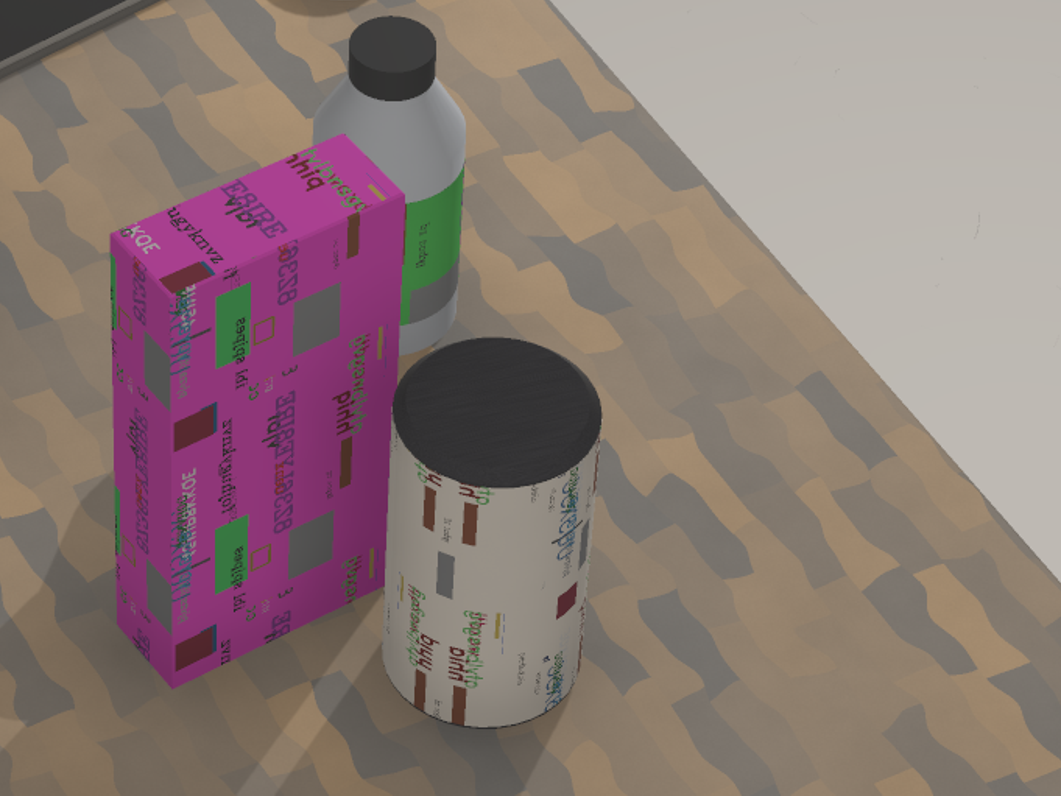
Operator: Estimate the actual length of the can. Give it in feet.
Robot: 0.4 feet
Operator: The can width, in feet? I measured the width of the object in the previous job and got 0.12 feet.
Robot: 0.2 feet
